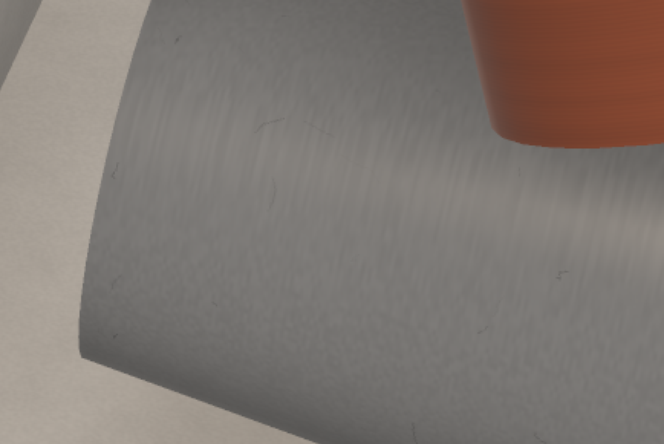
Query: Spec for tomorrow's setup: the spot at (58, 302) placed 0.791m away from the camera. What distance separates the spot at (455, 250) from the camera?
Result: 0.559m
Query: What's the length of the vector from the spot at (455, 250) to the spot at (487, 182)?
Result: 0.01m
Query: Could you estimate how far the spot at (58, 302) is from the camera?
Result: 0.637m
